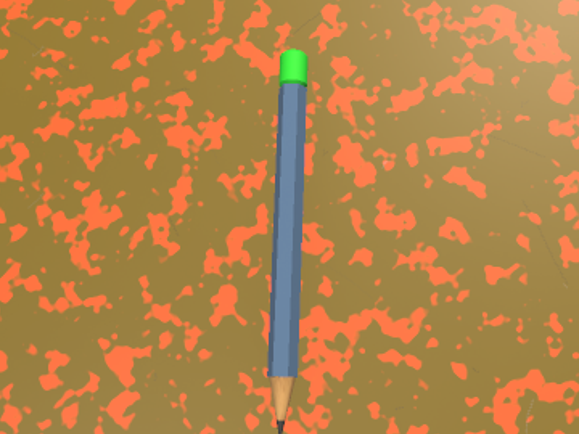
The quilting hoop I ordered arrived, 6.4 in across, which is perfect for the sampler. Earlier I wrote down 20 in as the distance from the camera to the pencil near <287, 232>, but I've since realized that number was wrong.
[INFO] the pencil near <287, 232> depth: 8.5 in
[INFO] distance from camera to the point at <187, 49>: 9.6 in
